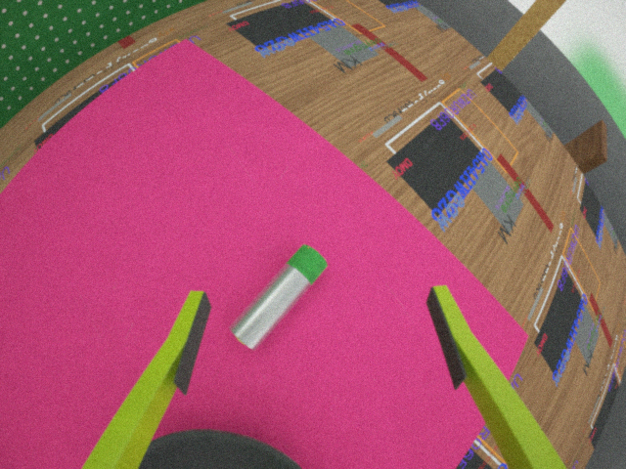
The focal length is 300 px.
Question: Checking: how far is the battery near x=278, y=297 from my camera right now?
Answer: 0.166 m

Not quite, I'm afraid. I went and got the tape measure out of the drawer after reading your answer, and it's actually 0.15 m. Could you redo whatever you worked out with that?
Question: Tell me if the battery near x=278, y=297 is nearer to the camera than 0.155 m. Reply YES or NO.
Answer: YES

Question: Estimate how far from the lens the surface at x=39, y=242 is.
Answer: 0.142 m

